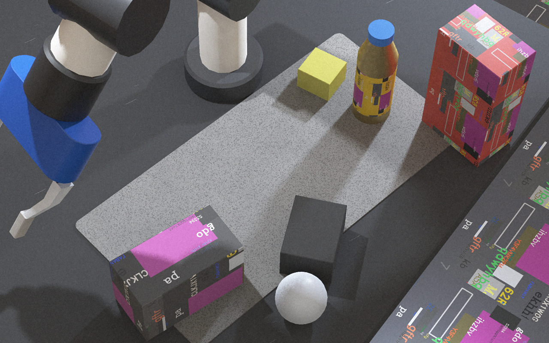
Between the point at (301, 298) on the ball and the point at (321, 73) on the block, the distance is 0.32 m.
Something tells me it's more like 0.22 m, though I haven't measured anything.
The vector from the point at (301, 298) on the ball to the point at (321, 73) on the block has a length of 0.32 m.
